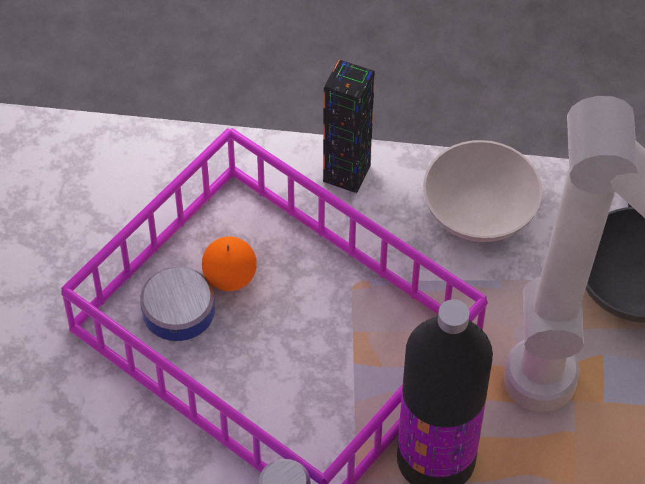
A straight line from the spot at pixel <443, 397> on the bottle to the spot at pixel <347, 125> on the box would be 1.4 ft long.
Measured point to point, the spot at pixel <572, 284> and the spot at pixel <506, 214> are 1.1 ft apart.
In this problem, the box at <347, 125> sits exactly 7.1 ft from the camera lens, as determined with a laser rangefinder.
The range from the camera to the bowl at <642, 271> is 7.2 ft.
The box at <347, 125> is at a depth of 7.1 ft.
